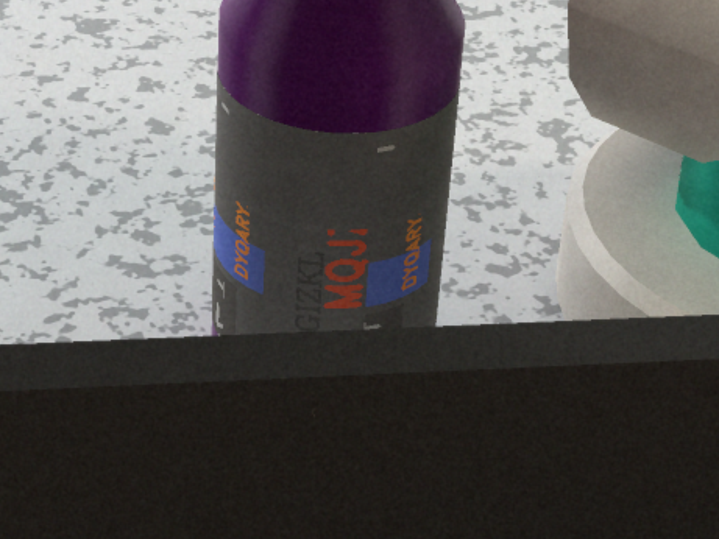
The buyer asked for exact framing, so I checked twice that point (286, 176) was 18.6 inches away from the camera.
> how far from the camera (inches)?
18.6
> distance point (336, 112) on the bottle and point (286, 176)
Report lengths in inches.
0.9
